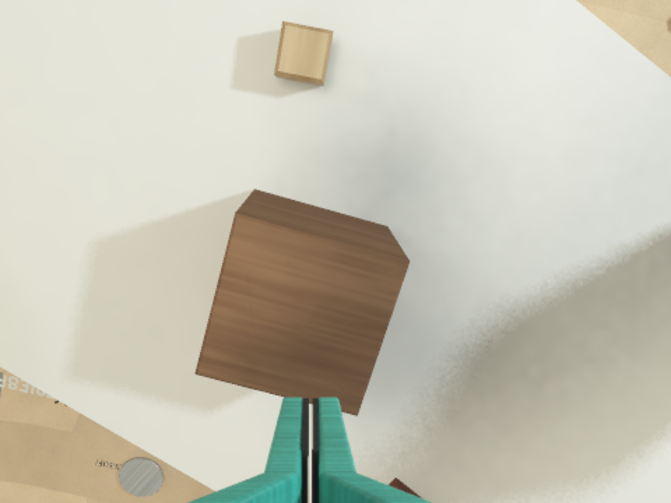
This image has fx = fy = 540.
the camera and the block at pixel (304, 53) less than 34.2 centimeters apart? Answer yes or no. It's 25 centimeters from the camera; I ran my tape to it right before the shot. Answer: yes
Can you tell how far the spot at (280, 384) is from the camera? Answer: 23.6 centimeters
